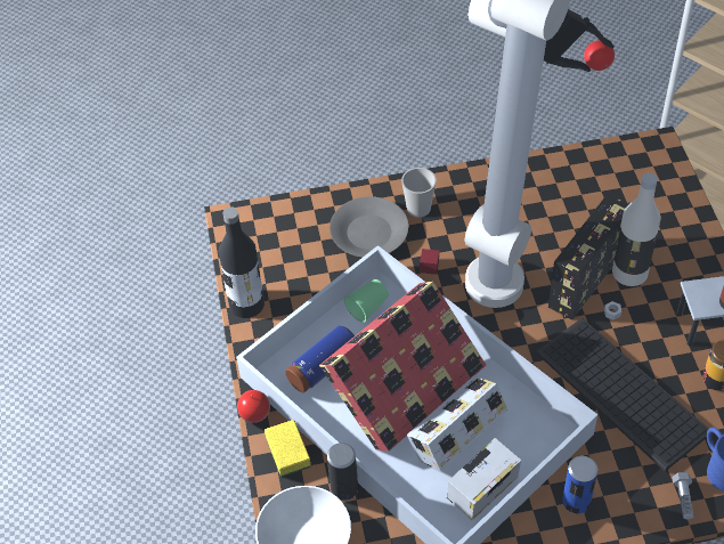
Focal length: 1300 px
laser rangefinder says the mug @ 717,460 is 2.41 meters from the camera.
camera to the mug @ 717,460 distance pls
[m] 2.41 meters.
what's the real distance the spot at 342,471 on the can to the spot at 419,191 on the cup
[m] 0.78 meters.
